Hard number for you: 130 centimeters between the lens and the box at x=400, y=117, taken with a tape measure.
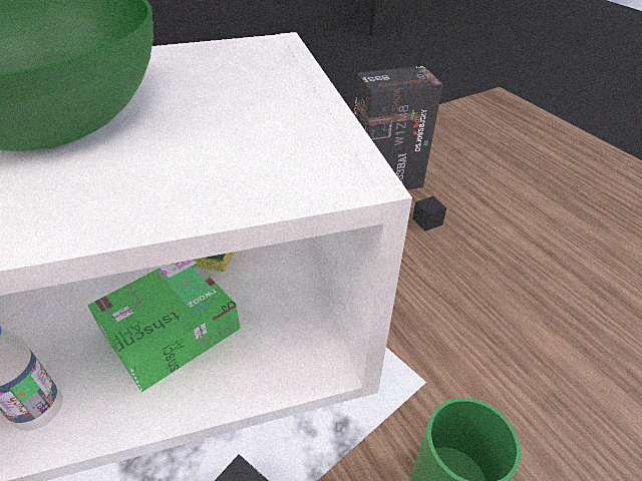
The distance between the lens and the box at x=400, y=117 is 130 centimeters.
